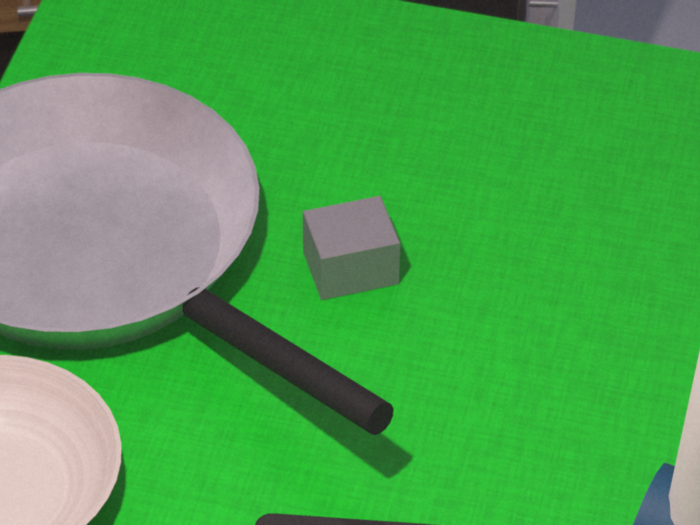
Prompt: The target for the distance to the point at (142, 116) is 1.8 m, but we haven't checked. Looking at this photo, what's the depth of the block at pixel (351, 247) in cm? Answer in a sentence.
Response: The z-distance from the camera to the block at pixel (351, 247) is 156.3 cm.

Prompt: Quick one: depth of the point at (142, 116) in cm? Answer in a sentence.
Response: The camera is separated from the point at (142, 116) by 166.9 cm.

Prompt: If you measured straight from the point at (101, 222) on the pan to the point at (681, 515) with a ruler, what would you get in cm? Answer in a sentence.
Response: The distance from the point at (101, 222) on the pan to the point at (681, 515) is 56.9 cm.

